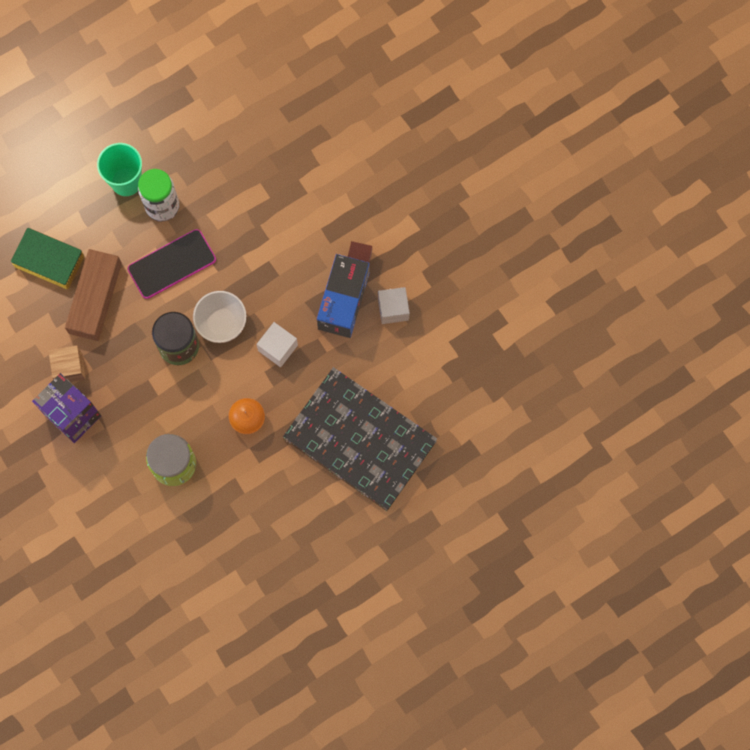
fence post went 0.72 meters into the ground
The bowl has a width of 0.1 meters.
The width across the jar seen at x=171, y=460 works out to 0.08 meters.
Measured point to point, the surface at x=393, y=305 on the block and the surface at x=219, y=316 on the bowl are 0.32 meters apart.
